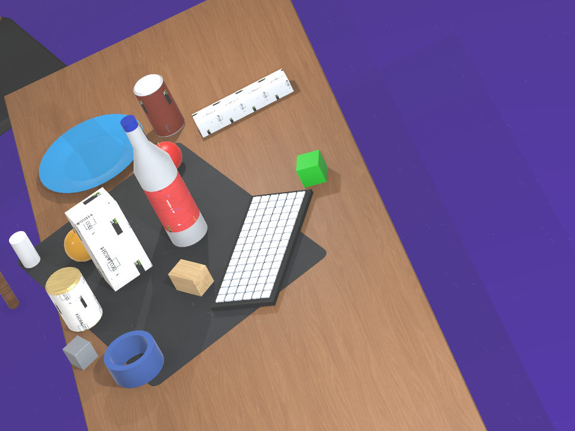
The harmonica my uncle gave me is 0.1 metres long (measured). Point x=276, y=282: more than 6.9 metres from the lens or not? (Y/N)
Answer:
N
